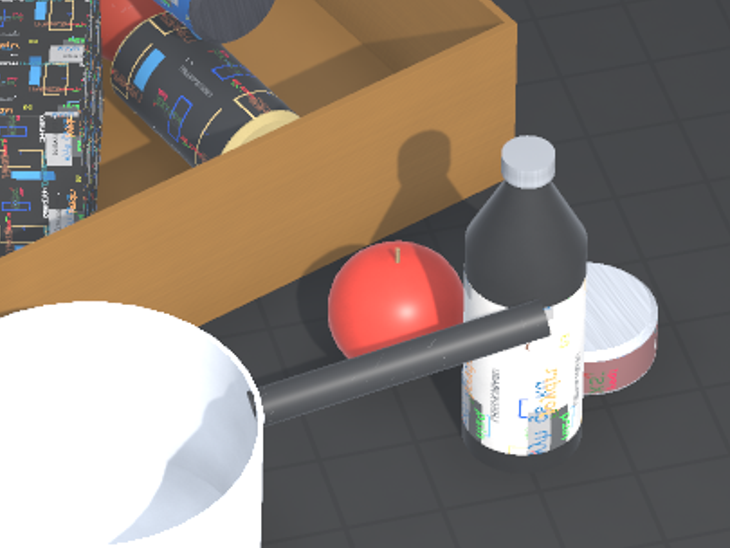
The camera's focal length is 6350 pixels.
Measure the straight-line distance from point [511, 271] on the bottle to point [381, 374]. roughly 0.09 metres
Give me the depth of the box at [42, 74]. roughly 3.67 metres
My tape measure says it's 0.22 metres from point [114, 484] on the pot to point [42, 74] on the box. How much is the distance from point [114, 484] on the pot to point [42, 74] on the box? 0.22 metres
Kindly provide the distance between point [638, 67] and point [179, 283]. roughly 0.34 metres
